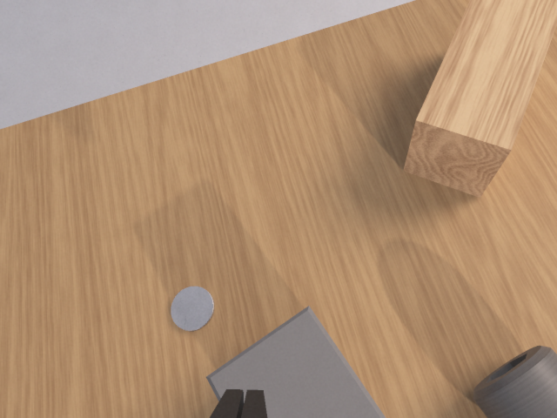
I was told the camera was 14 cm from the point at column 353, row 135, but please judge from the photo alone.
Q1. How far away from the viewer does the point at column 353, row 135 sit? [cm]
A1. Roughly 21.3 centimeters.

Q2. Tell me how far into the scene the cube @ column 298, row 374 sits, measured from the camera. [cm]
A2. Roughly 13.6 centimeters.

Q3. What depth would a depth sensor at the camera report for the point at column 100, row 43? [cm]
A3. Roughly 142.3 centimeters.

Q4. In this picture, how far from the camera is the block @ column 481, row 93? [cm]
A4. Roughly 16.6 centimeters.

